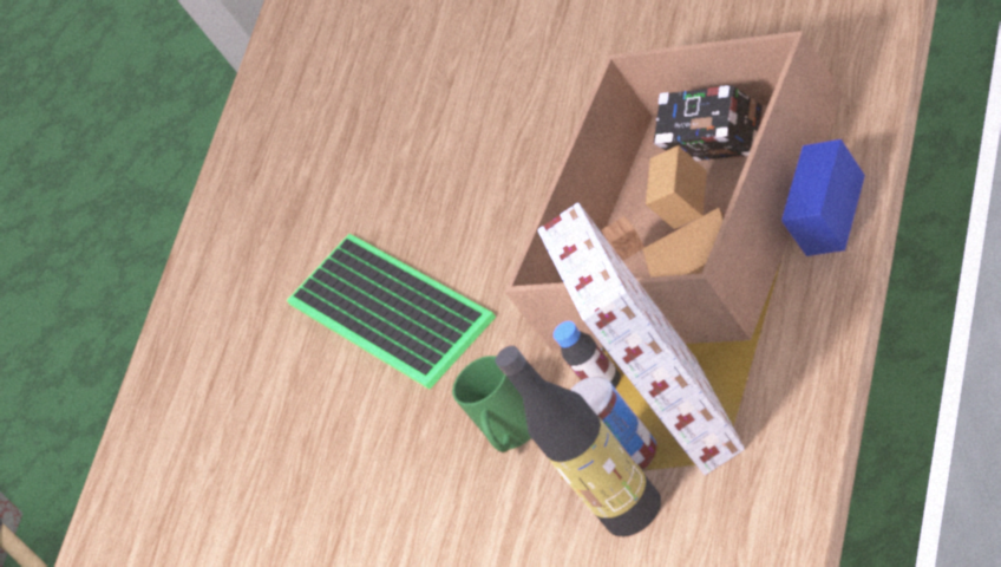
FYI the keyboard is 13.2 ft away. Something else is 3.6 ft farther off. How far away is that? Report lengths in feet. 16.8 ft
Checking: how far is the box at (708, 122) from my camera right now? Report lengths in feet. 12.6 ft
